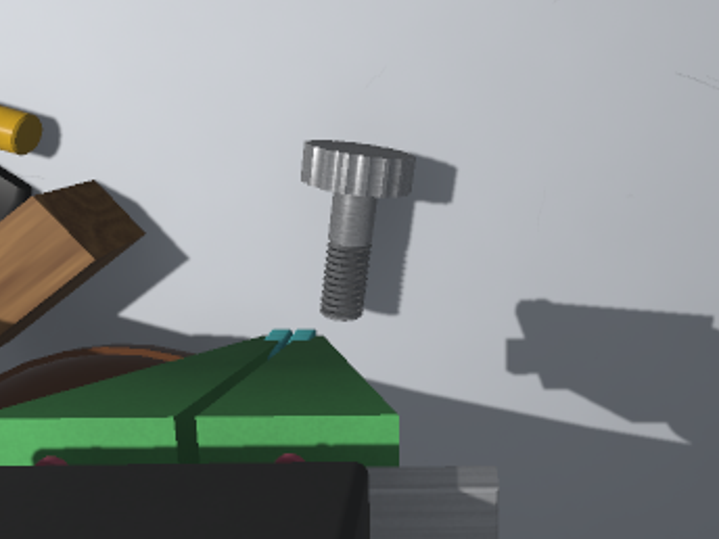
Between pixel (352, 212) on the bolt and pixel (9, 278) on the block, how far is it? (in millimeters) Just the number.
139
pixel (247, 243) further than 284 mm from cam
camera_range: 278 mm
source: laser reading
No
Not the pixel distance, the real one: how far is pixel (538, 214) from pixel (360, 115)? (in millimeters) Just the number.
96
